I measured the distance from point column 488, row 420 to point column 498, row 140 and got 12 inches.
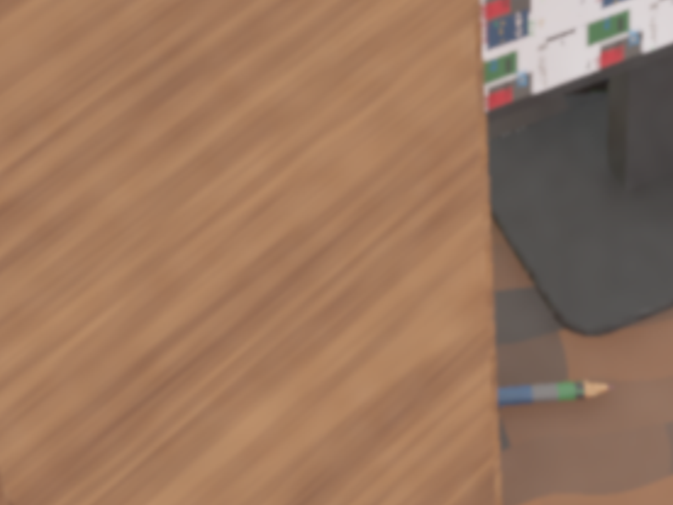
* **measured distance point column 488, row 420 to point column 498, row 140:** 12 inches
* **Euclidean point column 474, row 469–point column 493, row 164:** 11 inches
